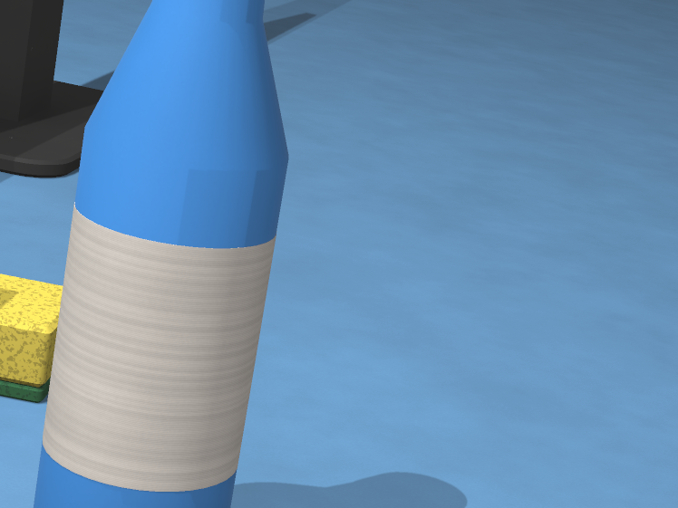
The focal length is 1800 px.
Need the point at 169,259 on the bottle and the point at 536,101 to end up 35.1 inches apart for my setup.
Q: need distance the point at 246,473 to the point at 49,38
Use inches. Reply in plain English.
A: The Euclidean distance from the point at 246,473 to the point at 49,38 measures 20.1 inches.
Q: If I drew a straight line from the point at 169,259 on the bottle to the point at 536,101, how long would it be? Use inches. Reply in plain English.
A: Between the point at 169,259 on the bottle and the point at 536,101, the distance is 40.5 inches.
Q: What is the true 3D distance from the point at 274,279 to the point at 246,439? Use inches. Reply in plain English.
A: The segment joining the point at 274,279 and the point at 246,439 has a length of 8.4 inches.
